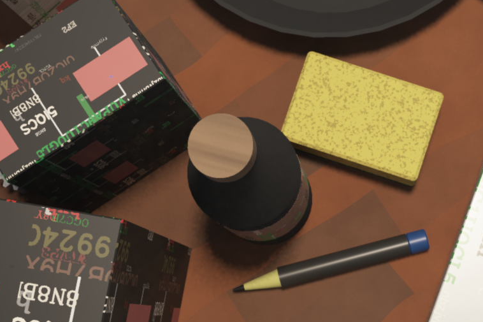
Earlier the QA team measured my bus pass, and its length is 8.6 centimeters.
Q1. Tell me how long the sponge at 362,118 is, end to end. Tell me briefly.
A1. The overall length of the sponge at 362,118 works out to 8.9 centimeters.

